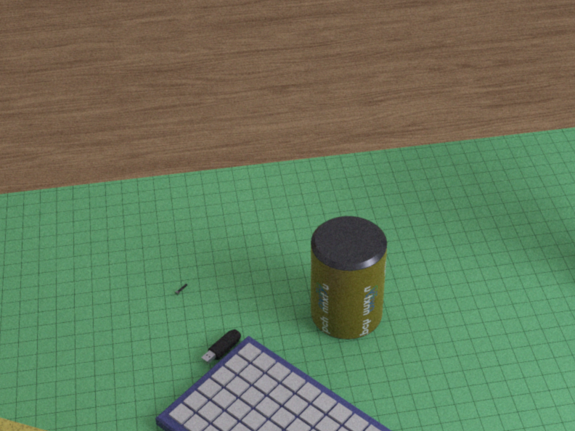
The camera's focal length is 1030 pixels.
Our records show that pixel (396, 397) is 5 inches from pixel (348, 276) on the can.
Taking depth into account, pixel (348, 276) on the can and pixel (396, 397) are 5 inches apart.
